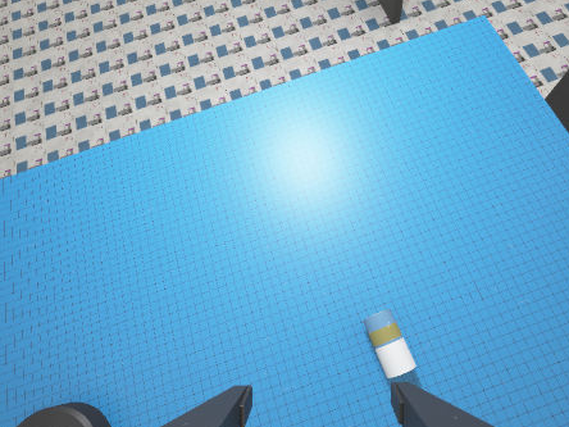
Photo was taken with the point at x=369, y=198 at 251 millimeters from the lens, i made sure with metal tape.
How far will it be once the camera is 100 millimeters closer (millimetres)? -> 151
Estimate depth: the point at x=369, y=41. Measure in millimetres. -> 1322
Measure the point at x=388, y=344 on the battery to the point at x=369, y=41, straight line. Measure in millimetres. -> 1419
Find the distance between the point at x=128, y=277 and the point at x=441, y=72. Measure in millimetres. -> 330
